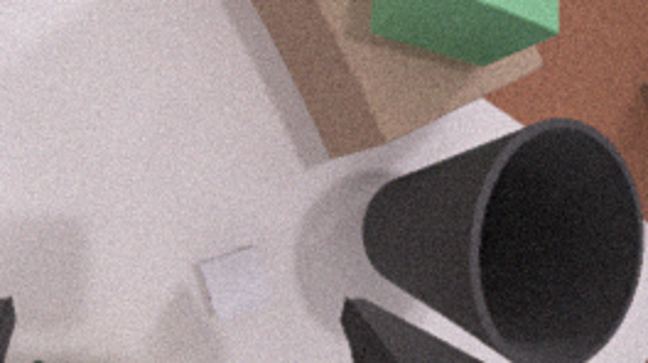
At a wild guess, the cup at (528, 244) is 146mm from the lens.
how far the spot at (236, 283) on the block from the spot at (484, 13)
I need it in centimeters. 14.5 centimetres.
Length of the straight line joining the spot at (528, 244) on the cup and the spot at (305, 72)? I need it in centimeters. 11.9 centimetres.
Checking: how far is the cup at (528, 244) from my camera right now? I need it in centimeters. 22 centimetres.
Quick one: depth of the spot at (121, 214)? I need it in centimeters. 22.5 centimetres.
